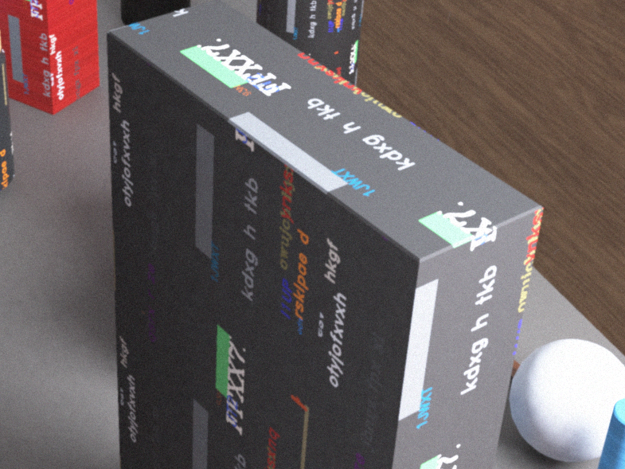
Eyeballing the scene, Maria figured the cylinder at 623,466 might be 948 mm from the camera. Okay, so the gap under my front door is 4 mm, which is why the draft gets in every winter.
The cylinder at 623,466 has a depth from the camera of 697 mm.
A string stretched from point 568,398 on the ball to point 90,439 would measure 261 mm.
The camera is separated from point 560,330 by 866 mm.
